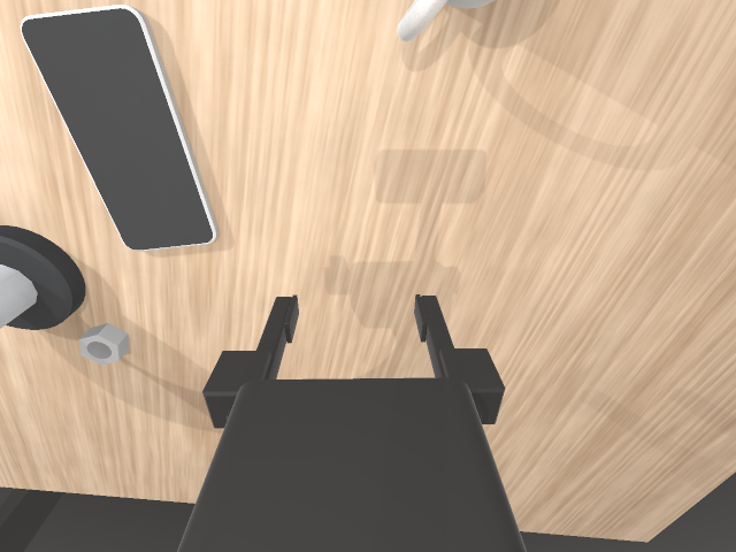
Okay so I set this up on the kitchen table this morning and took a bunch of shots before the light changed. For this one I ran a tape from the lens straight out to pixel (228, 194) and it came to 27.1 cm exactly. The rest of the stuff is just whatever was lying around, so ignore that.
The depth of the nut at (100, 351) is 33 cm.
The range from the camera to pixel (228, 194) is 27.1 cm.
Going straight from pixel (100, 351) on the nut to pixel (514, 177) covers 39.6 cm.
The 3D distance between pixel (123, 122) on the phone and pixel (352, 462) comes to 26.5 cm.
